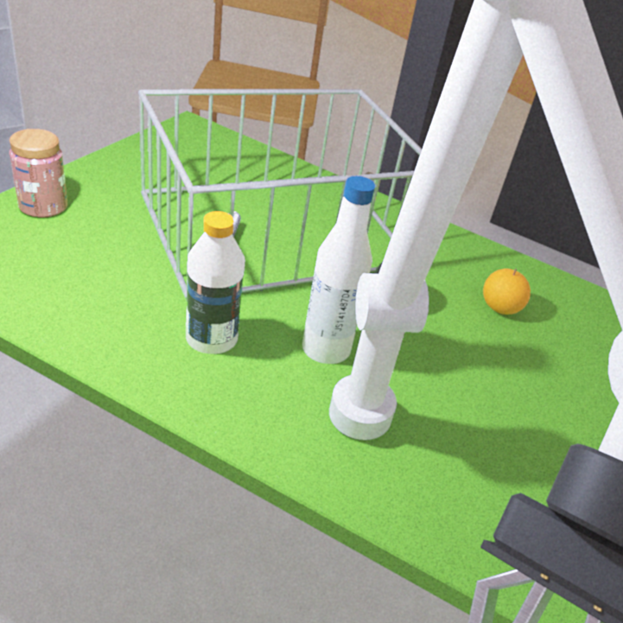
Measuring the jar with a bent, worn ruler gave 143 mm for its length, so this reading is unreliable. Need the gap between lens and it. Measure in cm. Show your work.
Physical size ≈ 11.4 cm
Endpoints: (32, 128), (44, 216)
Size in the image = sqrt((44 - 32)^2 + (216 - 128)^2) = 89 px
Focal length ≈ 660 px
Distance from the camera = focal length * physical size / size in the image = 660 * 11.4 / 89 = 84.5 cm
